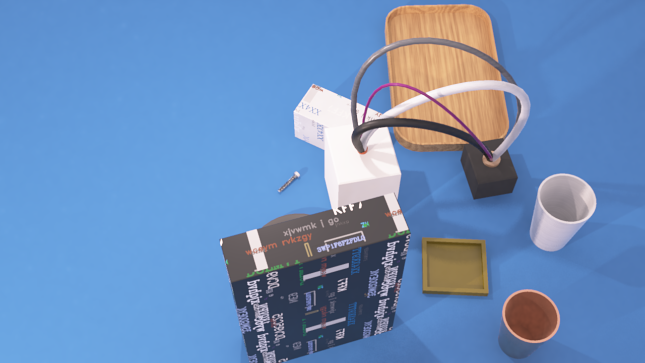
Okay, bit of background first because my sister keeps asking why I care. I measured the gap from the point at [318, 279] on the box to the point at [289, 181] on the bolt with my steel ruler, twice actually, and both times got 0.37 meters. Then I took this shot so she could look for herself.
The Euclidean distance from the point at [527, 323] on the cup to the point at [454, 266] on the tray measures 0.13 meters.
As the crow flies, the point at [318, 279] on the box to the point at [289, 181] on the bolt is 0.37 meters.
